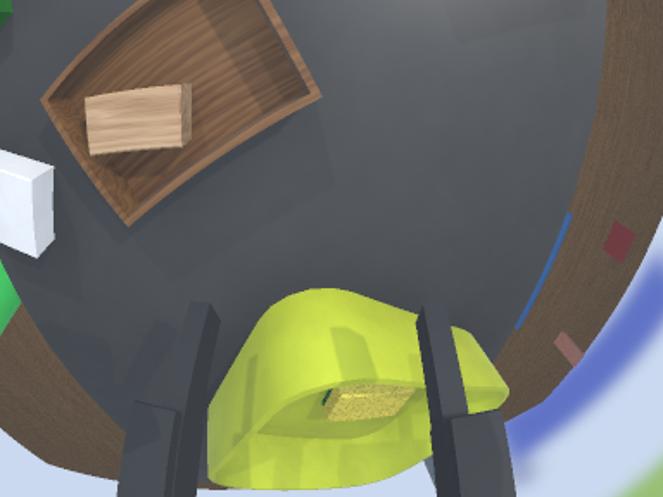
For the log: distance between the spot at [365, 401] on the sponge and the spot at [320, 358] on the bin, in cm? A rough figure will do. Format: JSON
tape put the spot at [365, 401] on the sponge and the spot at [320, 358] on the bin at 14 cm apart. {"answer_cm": 14}
